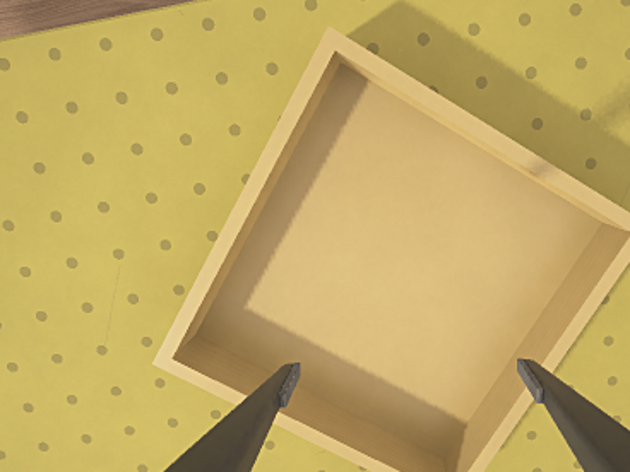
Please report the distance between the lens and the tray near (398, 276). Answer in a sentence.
Measured from the camera, the tray near (398, 276) is 278 mm away.
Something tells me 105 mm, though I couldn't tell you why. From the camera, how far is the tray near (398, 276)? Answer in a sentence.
The camera is separated from the tray near (398, 276) by 278 mm.
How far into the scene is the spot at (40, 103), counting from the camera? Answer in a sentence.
Relative to the camera, the spot at (40, 103) sits at a depth of 290 mm.
